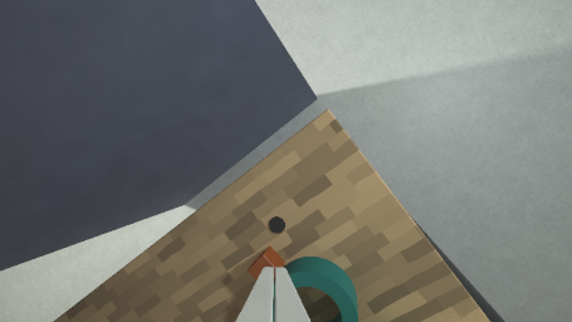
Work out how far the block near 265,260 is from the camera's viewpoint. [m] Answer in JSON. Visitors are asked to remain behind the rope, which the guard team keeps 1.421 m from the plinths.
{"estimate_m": 0.355}
